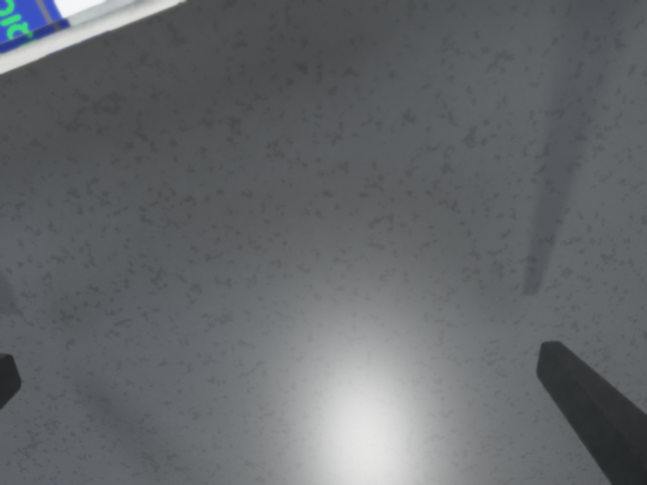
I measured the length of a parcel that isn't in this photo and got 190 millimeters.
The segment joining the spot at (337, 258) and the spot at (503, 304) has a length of 35 millimeters.
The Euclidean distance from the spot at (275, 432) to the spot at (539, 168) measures 79 millimeters.
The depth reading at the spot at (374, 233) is 82 millimeters.
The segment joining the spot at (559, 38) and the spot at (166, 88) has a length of 63 millimeters.
